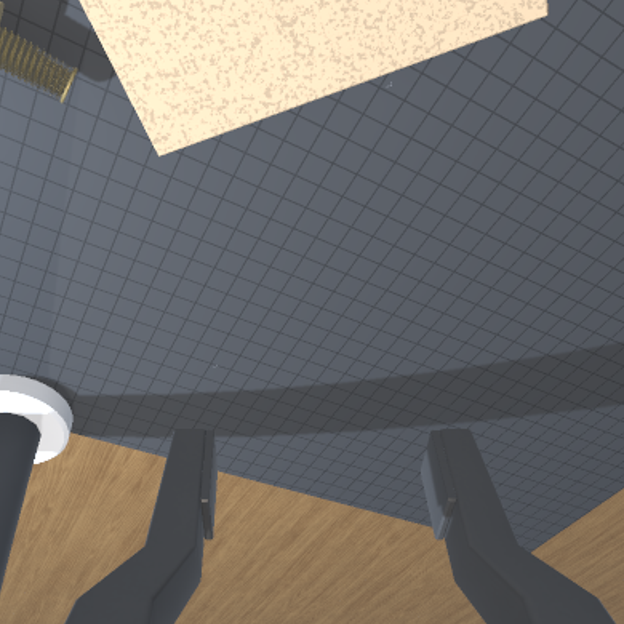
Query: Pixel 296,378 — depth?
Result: Looks like 50.5 centimetres.
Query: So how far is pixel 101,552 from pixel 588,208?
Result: Roughly 184.8 centimetres in a straight line.
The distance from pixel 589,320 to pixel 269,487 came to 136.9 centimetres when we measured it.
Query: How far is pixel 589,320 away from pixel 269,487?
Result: I get 136.9 centimetres.
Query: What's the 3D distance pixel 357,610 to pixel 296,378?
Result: I get 203.4 centimetres.
